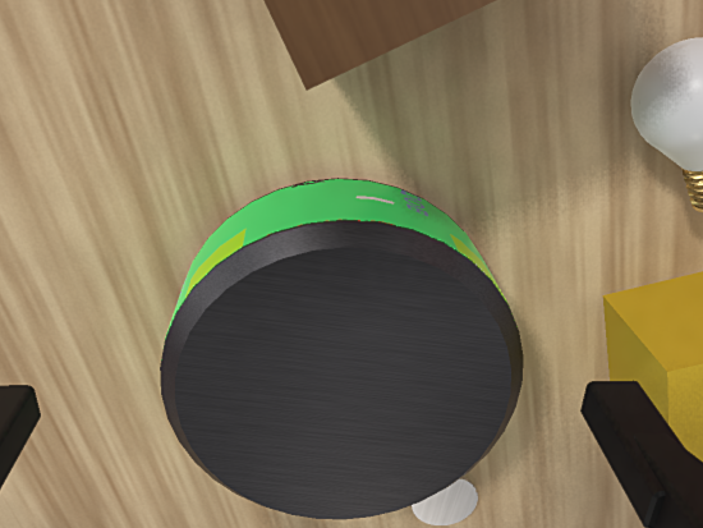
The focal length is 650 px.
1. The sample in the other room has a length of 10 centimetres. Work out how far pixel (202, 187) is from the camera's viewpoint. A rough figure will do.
16 centimetres
